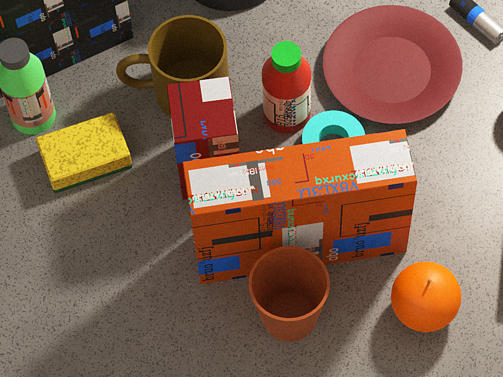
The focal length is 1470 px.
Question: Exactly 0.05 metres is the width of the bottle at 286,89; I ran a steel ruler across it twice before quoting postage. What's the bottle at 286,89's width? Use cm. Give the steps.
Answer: Actual size = 5.0 cm (as stated)
So the width is 5.0 cm.
